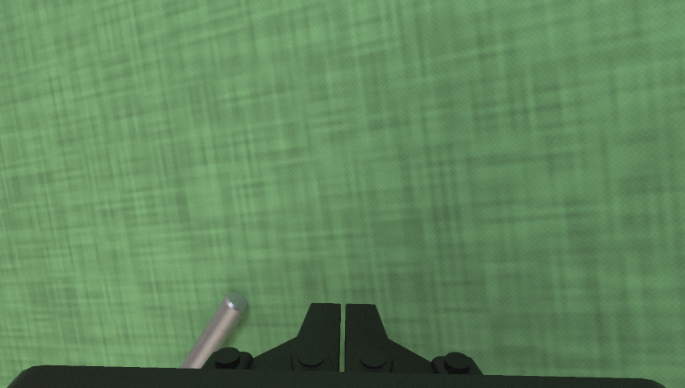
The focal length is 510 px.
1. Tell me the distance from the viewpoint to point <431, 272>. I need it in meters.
about 0.118m
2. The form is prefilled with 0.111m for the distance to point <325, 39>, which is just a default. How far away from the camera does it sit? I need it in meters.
about 0.12m
